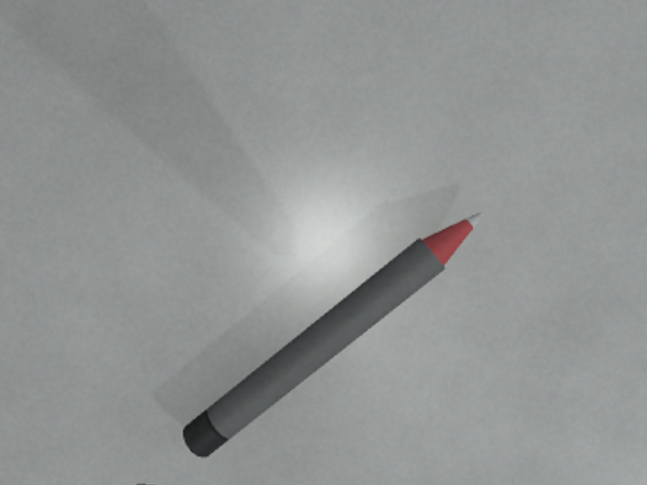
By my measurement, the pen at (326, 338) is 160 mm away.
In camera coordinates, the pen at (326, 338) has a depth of 160 mm.
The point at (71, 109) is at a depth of 153 mm.
